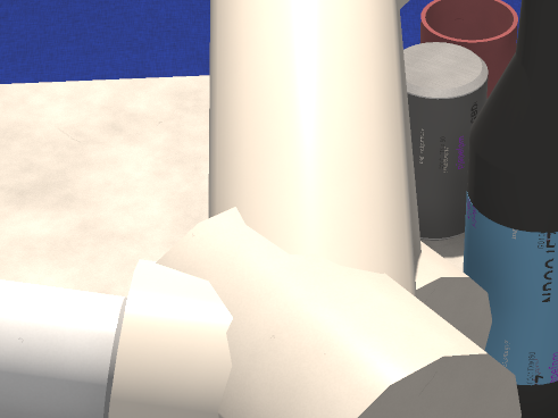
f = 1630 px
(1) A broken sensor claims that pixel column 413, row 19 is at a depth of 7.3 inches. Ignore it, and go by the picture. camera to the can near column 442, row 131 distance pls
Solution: Somewhere near 41.2 inches.
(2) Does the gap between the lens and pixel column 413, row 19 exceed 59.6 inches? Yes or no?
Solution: Yes.
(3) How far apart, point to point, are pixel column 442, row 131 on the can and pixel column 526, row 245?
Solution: Roughly 7.5 inches in a straight line.
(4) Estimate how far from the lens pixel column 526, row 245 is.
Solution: Approximately 34.3 inches.
